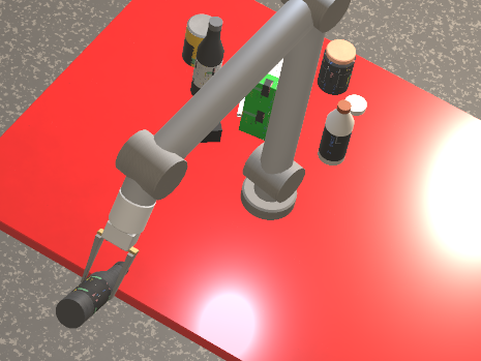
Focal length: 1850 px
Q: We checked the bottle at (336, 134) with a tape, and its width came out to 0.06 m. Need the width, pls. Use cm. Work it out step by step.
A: True size = 6.0 cm (your figure)
No estimate is needed, so the answer is 6.0 cm.
